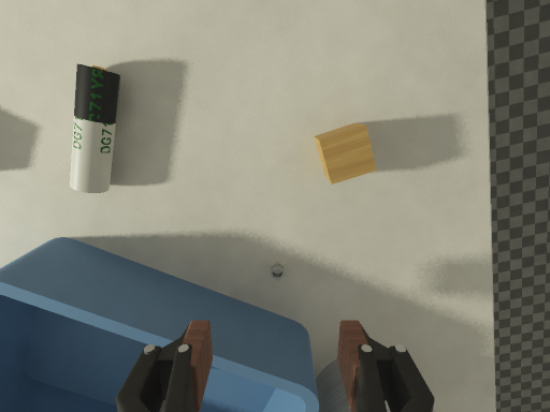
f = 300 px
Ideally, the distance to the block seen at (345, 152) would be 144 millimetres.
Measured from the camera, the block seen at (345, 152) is 166 millimetres away.
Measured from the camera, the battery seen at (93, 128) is 169 millimetres away.
